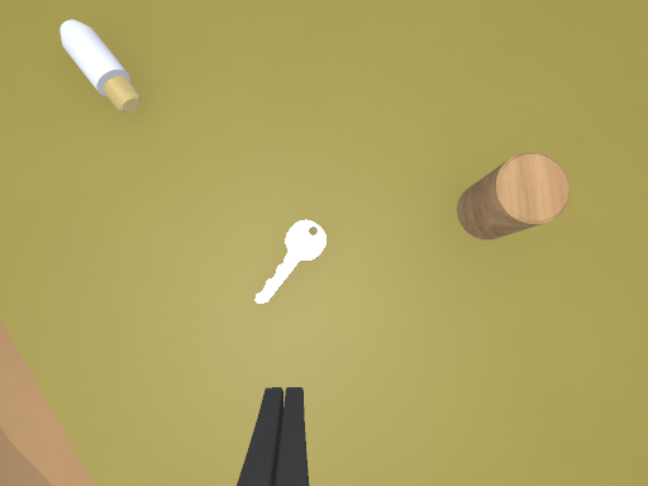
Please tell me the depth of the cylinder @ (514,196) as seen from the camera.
14.2 cm
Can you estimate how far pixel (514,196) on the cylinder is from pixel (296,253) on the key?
9.3 cm
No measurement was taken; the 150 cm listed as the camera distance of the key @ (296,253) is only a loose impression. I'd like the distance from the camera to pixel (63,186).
18.7 cm
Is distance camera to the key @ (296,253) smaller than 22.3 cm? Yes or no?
yes
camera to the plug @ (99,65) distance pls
17.7 cm
